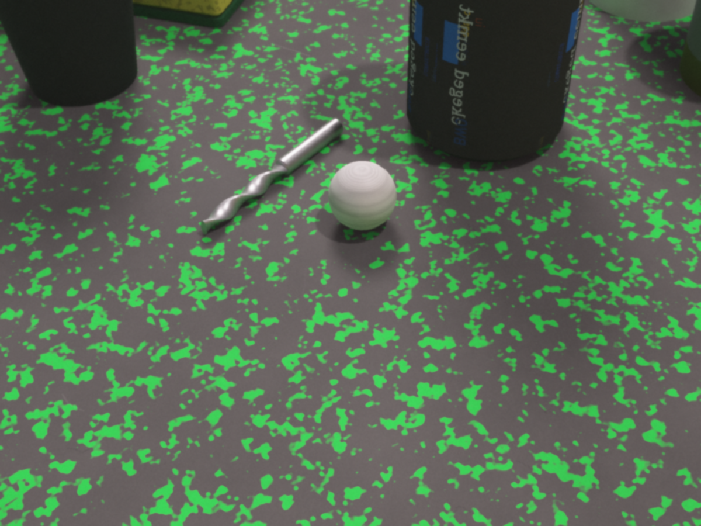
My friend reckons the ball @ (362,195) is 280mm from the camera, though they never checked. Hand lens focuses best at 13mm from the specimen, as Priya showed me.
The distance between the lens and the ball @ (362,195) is 338mm.
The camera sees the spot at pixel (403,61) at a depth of 439mm.
